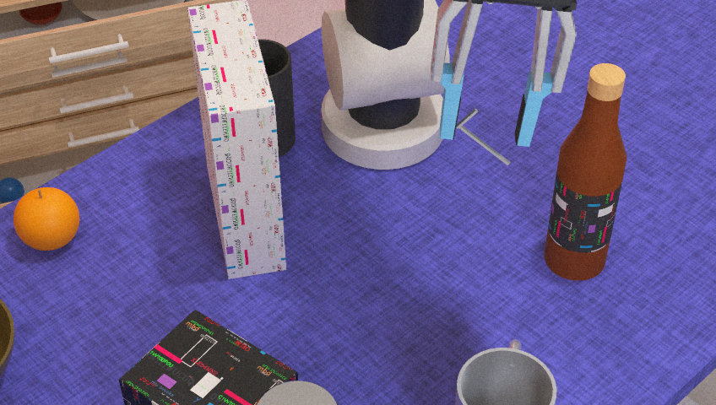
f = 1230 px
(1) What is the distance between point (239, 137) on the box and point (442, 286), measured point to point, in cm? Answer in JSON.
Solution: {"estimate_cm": 25.7}
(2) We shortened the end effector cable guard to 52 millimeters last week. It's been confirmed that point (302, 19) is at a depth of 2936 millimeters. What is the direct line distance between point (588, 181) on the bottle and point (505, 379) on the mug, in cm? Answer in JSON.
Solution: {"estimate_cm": 20}
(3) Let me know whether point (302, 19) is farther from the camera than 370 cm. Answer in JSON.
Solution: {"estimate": false}
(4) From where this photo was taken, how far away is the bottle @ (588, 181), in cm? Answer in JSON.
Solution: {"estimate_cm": 109}
